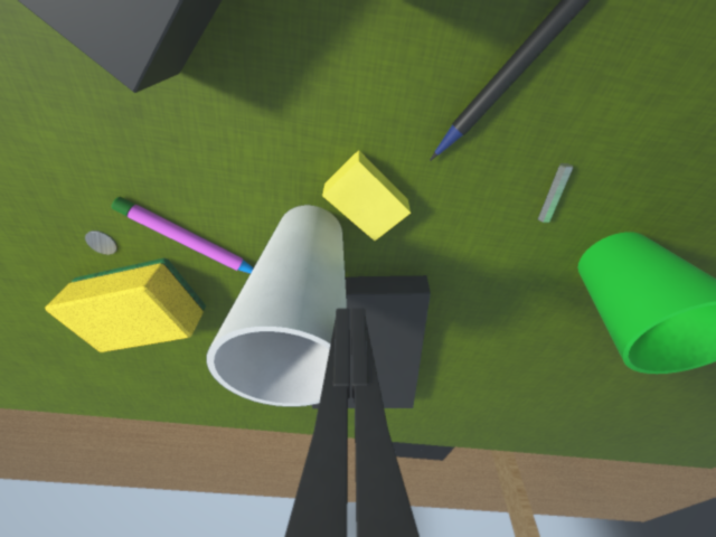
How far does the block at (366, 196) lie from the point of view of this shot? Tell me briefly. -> Roughly 19.9 cm.
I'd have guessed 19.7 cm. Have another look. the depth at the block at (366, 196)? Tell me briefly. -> 19.9 cm or so.
